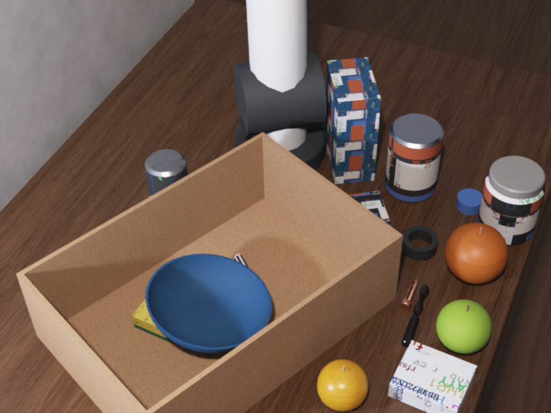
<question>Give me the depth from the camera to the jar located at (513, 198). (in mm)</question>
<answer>around 1181 millimetres</answer>
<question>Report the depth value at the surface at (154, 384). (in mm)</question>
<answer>around 1090 millimetres</answer>
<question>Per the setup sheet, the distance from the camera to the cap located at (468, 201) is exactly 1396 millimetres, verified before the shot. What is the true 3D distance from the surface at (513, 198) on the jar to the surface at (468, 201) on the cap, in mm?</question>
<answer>around 115 millimetres</answer>
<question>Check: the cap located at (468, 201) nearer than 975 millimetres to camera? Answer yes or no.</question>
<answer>no</answer>
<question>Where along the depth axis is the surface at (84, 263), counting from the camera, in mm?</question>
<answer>around 1227 millimetres</answer>
